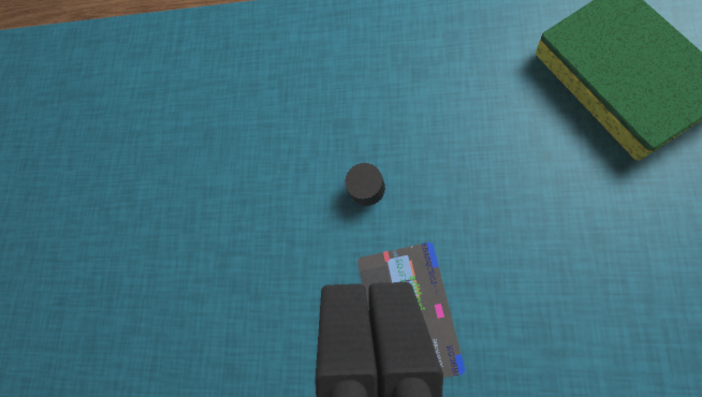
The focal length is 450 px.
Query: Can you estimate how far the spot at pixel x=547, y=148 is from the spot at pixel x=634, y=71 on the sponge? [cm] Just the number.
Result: 7.2
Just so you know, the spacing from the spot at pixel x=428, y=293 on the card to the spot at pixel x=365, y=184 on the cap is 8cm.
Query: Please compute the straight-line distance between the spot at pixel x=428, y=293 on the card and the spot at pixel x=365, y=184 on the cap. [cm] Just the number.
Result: 8
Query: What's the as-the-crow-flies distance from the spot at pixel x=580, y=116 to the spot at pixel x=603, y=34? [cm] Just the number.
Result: 5.3
